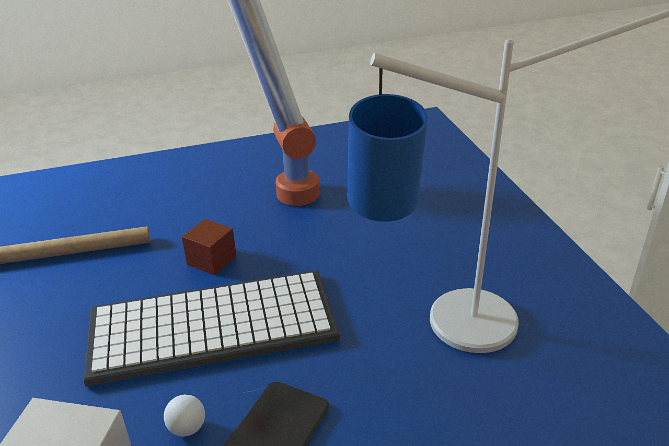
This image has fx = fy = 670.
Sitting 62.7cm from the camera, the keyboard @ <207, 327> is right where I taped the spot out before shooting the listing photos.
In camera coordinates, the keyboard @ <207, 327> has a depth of 62.7cm.
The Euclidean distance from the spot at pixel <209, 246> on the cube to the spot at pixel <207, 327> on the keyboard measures 9.5cm.
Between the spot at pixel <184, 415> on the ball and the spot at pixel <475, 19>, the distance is 282.6cm.
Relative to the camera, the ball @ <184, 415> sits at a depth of 52.4cm.
